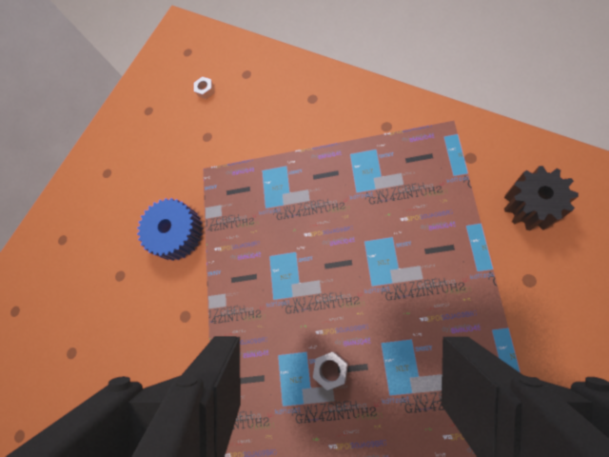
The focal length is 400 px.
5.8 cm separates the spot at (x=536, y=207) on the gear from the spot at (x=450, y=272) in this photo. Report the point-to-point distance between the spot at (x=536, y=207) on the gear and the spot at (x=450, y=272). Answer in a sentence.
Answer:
From the spot at (x=536, y=207) on the gear to the spot at (x=450, y=272) it is 5.8 cm.
